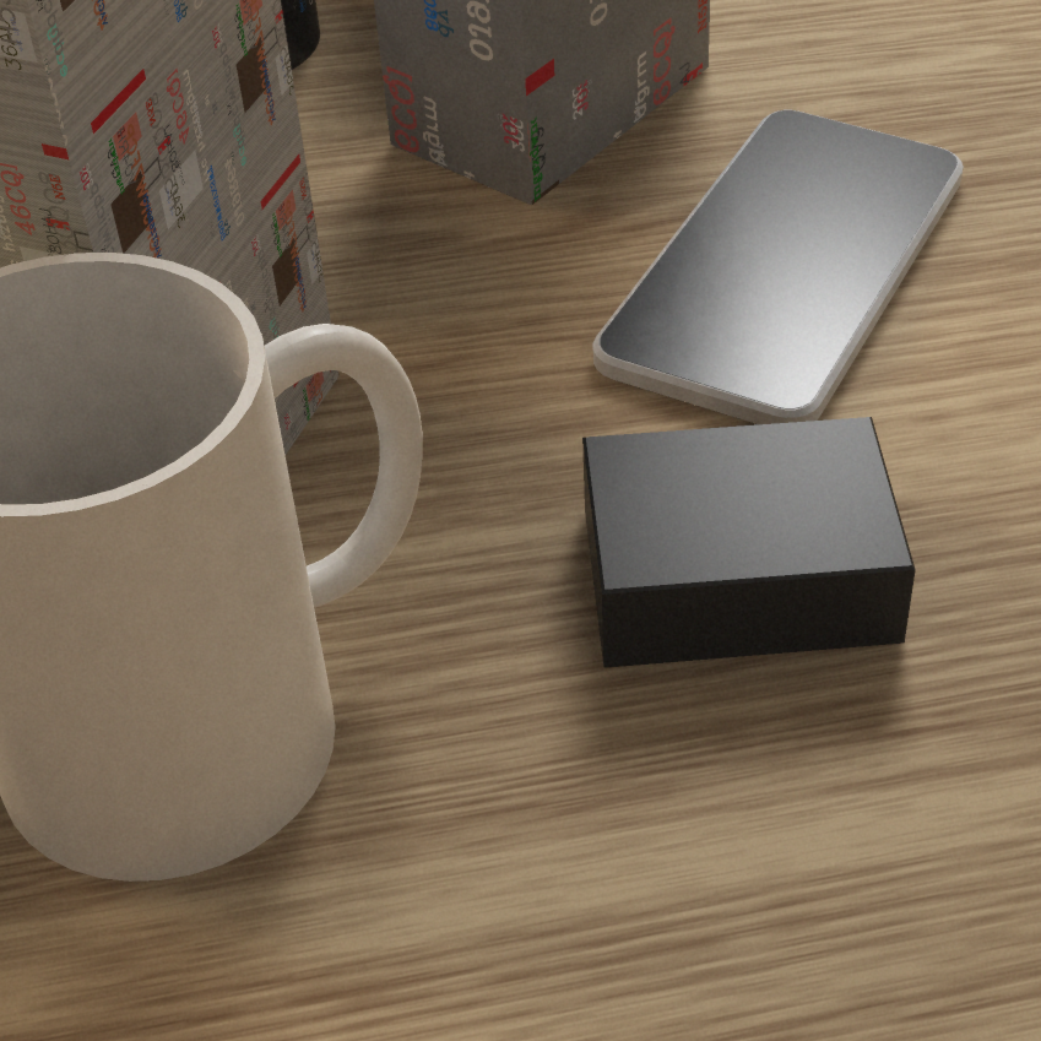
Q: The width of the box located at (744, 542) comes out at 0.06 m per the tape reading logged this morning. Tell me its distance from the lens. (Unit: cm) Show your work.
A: Real size = 6.0 cm (given)
Opposite edges: (589, 552), (902, 527)
Size in the image = √((902 - 589)² + (552 - 527)²) = 314 px
Focal length ≈ 1860 px
Distance from the camera = focal length · real size / size in the image = 1860 · 6.0 / 314 = 35.5 cm
